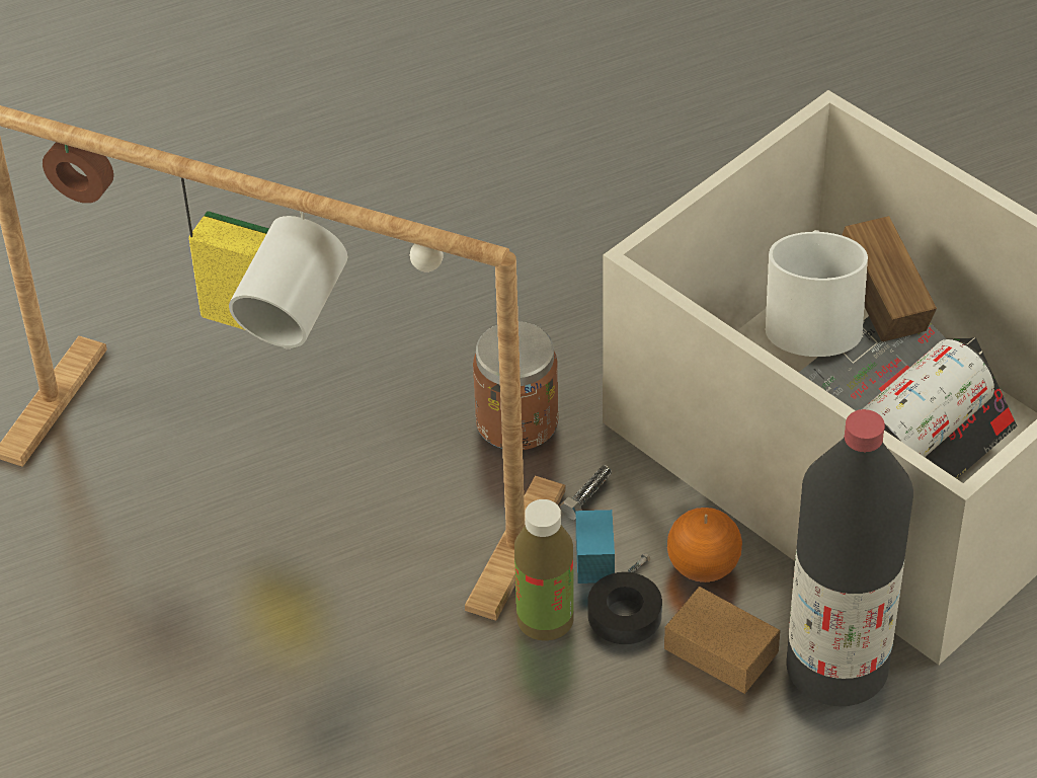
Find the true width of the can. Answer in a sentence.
In reality, the can is 0.06 m wide.

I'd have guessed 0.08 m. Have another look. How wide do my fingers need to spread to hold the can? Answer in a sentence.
For the can, the width is 0.06 m.

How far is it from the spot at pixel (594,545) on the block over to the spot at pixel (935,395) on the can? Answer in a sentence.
Taking depth into account, the spot at pixel (594,545) on the block and the spot at pixel (935,395) on the can are 0.32 m apart.

